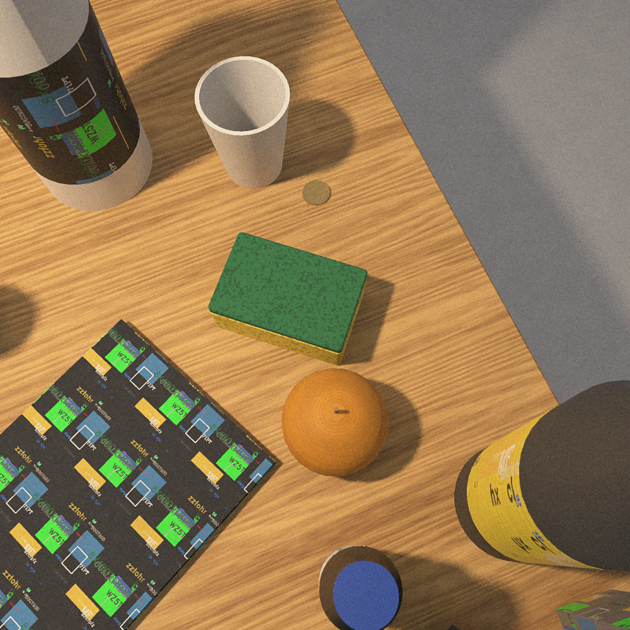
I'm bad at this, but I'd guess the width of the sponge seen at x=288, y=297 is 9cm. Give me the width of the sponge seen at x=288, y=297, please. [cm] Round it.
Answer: 10cm
